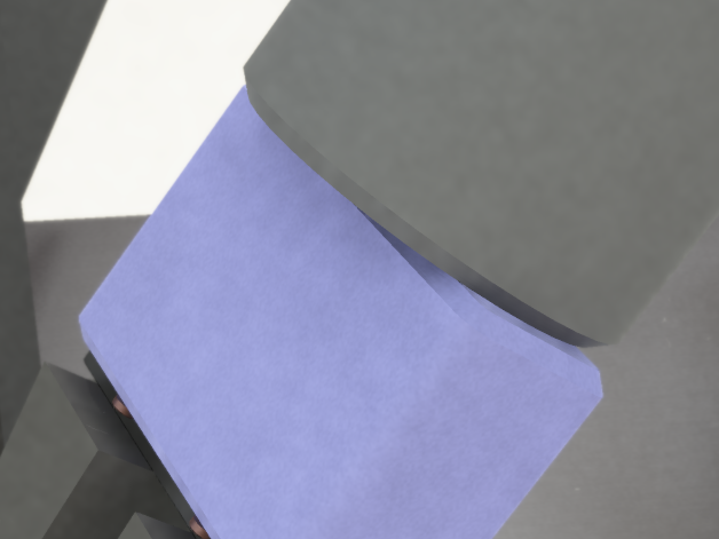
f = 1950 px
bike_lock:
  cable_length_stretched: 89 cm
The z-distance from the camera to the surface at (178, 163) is 210 cm.
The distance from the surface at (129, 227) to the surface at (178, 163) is 107.1 cm.
